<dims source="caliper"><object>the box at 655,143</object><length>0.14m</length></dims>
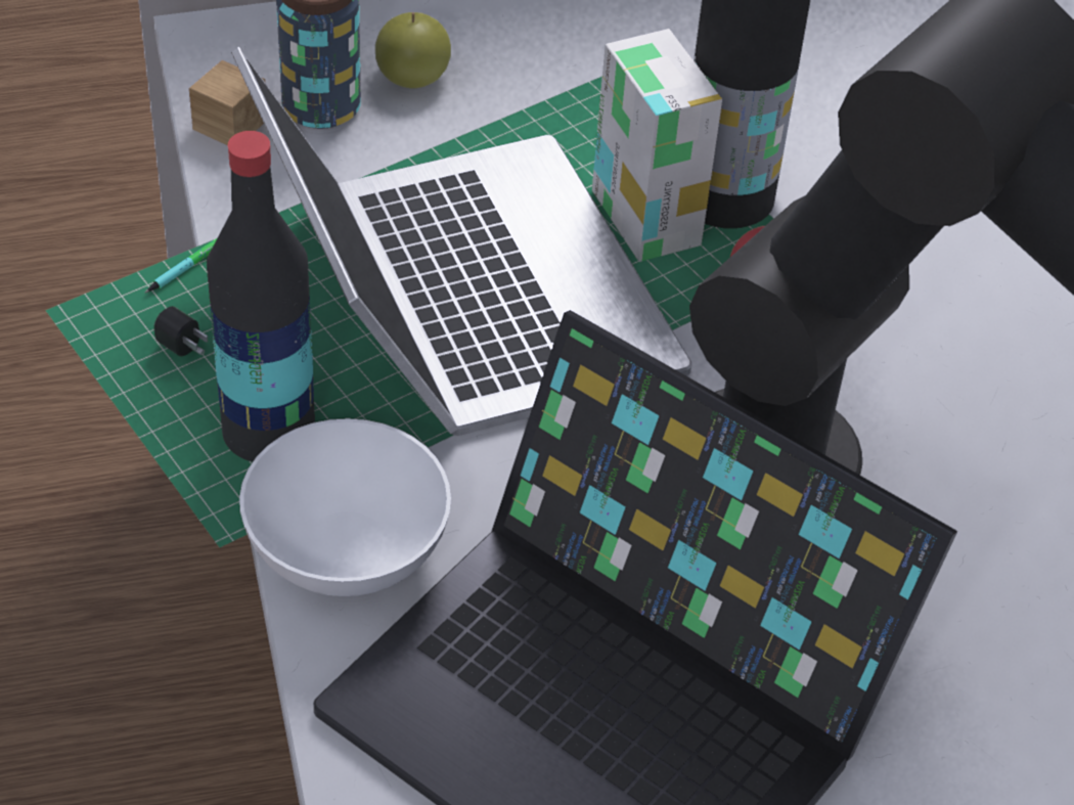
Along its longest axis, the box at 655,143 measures 0.14m.
